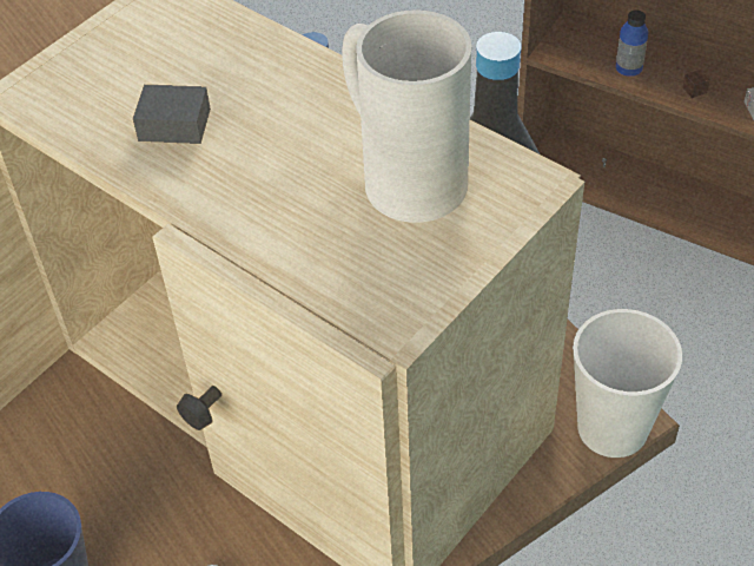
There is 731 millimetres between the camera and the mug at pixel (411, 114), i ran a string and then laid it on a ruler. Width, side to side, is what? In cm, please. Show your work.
Depth = 73.1 cm (your figure)
Endpoints: (361, 116), (469, 116)
Span in the image = 469 - 361 = 108 px
Focal length ≈ 1260 px
True span = depth × span in the image / focal length = 73.1 × 108 / 1260 = 6.3 cm
